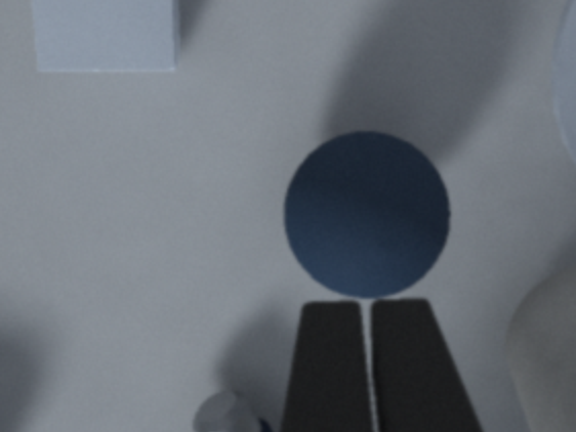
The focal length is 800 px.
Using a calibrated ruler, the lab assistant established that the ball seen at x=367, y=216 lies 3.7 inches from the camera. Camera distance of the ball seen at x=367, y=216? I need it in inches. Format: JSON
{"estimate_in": 3.7}
